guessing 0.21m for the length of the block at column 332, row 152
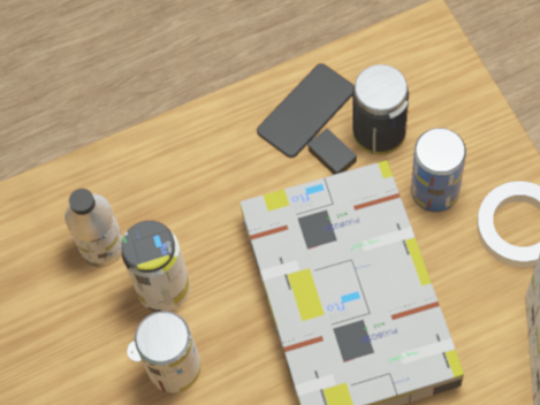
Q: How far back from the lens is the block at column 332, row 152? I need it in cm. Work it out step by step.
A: True size ~ 6.1 cm
Opposite edges: (316, 137), (347, 168)
Size in pixels = sqrt((347 - 316)**2 + (168 - 137)**2) = 44 px
Focal length ~ 1300 px
Depth = focal length * true size / size in pixels = 1300 * 6.1 / 44 = 180.2 cm
